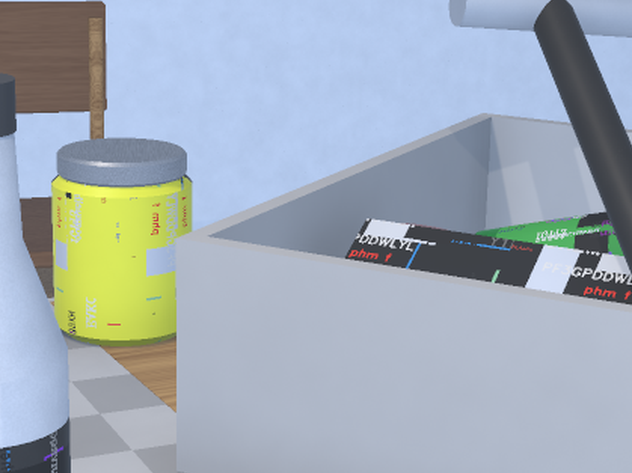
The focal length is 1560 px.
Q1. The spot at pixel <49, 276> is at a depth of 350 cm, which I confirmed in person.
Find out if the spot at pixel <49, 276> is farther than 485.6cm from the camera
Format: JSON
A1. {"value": false}

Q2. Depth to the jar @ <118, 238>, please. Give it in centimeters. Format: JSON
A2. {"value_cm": 77.3}

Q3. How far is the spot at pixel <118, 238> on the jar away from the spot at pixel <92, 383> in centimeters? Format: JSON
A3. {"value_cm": 7.6}

